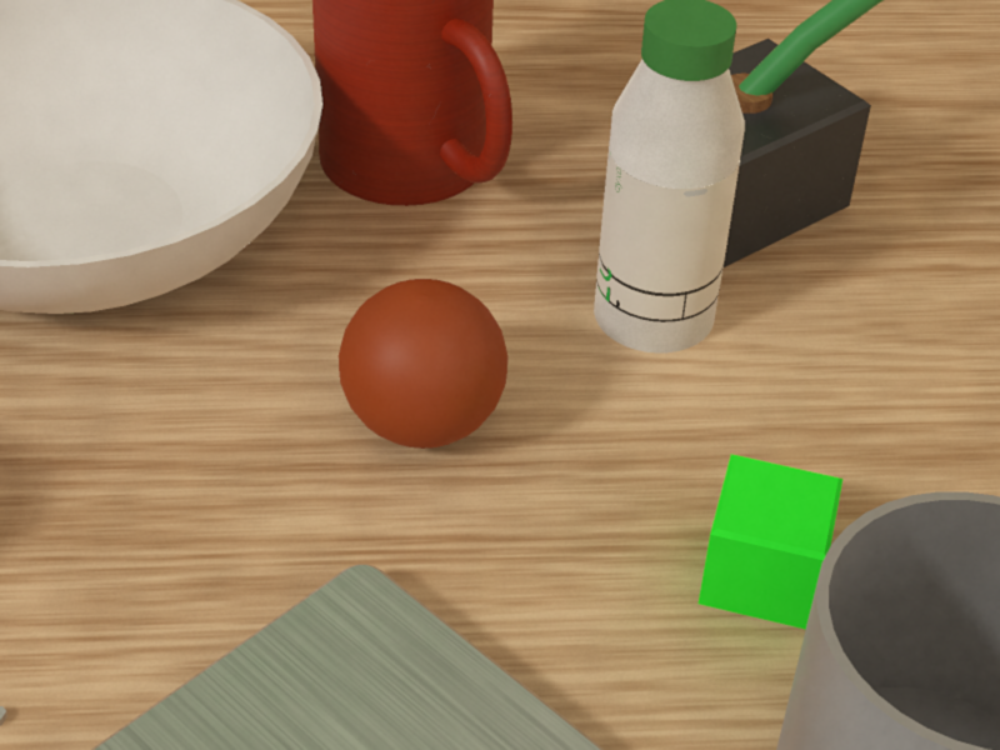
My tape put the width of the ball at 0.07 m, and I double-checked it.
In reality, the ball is 0.07 m wide.
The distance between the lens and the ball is 0.7 m.
